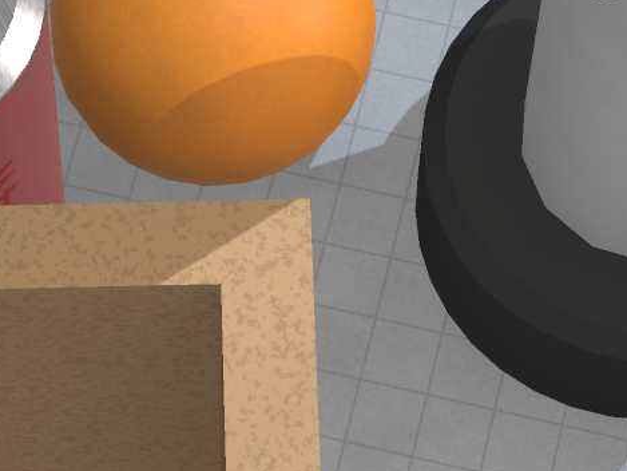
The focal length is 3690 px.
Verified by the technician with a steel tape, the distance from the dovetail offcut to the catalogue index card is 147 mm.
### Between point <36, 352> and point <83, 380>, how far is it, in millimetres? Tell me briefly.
13 mm or so.

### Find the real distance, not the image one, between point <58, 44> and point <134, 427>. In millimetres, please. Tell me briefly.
Roughly 139 mm in a straight line.

